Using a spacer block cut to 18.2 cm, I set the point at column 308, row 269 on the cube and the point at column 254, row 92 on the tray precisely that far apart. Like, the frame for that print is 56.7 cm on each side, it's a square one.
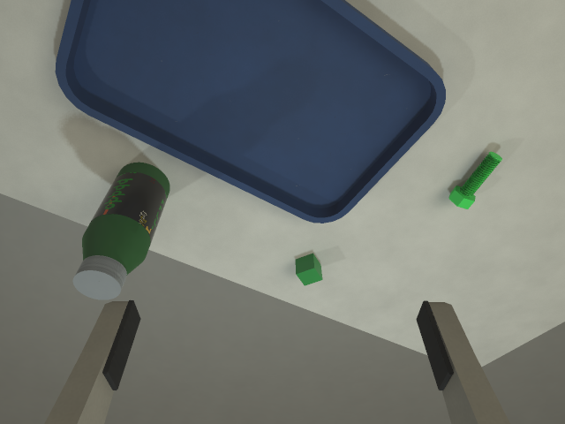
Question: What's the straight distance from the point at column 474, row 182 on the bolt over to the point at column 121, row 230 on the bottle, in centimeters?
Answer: ~28.2 cm

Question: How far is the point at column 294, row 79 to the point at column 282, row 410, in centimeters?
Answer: ~234 cm

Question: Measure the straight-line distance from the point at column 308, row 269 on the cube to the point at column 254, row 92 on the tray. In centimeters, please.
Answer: 18.2 cm

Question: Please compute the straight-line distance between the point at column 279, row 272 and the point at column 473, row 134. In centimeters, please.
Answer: ~22.8 cm

